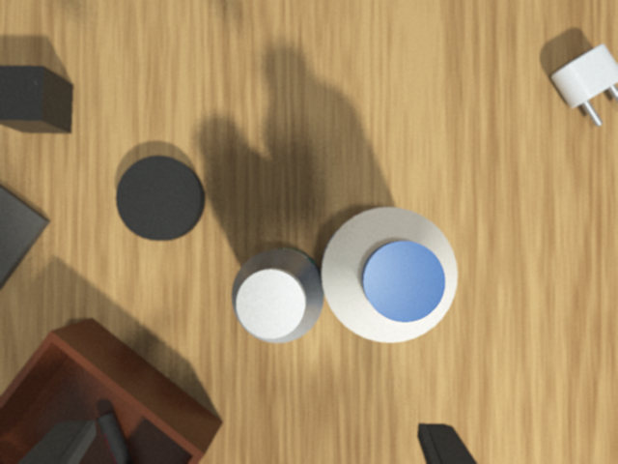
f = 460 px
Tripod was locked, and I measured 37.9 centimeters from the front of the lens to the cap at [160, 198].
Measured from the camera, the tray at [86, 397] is 39 centimeters away.
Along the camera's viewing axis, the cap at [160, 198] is 37.9 centimeters out.
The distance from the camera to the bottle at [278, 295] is 26 centimeters.
